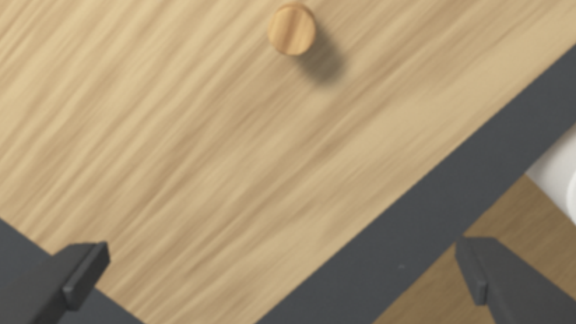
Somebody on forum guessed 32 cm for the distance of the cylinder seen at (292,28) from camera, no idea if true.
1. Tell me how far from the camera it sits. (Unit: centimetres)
About 35.9cm
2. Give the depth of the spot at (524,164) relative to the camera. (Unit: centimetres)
About 44.1cm
